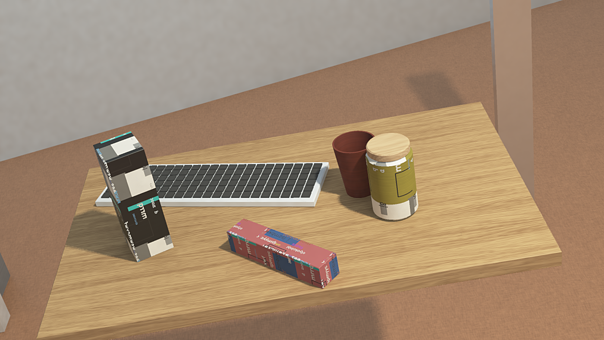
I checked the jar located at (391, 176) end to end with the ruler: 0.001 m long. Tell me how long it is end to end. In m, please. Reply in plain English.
That 0.001 m doesn't fit this picture. I'd estimate 0.15 m.
